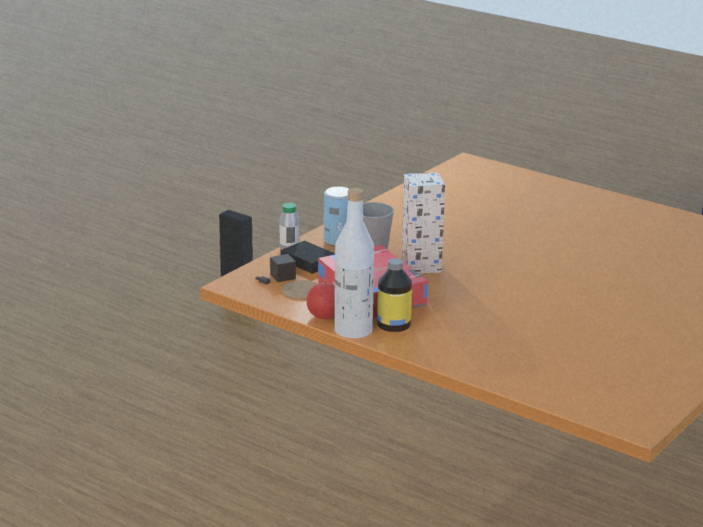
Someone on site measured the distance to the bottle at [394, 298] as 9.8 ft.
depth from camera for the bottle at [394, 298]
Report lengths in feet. 9.8
